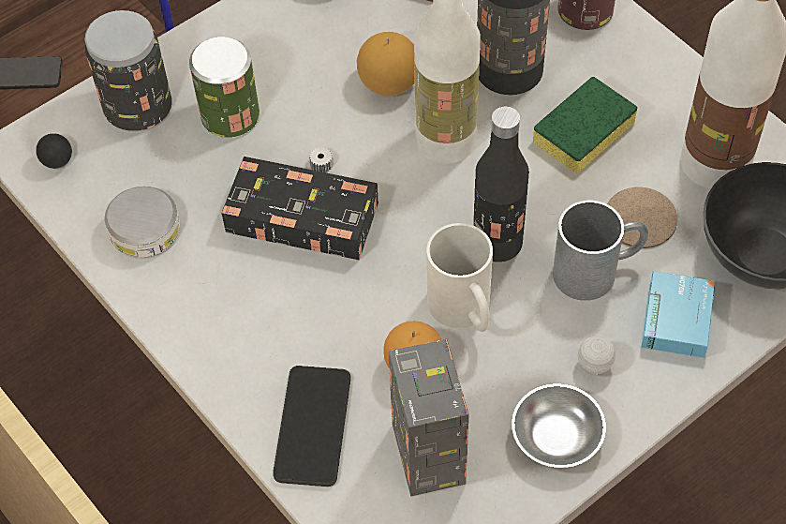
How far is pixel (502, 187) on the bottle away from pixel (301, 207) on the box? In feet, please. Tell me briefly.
About 0.8 ft, straight-line.

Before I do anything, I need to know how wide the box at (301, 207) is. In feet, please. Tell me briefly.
About 0.3 ft.

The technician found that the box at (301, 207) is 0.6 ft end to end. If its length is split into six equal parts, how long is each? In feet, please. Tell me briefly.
That would be 0.1 ft.

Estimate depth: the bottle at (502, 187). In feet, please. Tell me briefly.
The depth is 5.6 ft.

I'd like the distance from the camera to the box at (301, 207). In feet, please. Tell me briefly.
6 ft.

